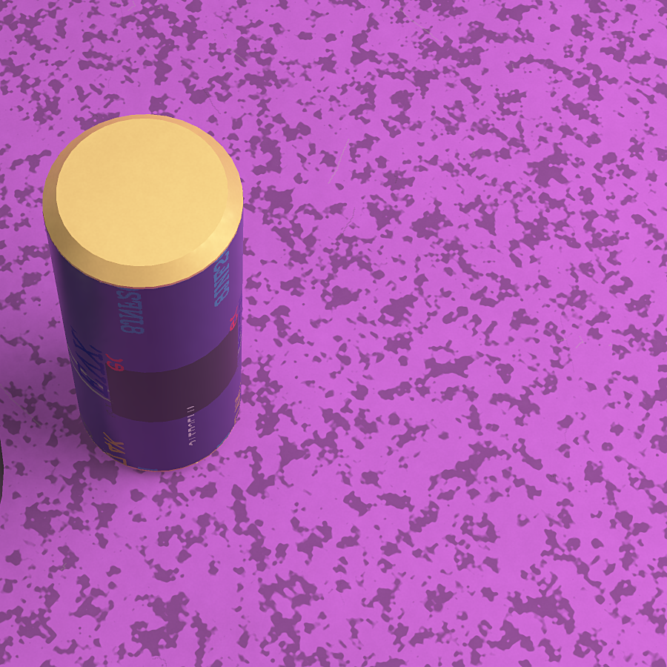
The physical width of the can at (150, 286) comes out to 51 mm.
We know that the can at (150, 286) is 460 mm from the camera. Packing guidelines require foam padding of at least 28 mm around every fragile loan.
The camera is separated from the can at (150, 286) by 460 mm.
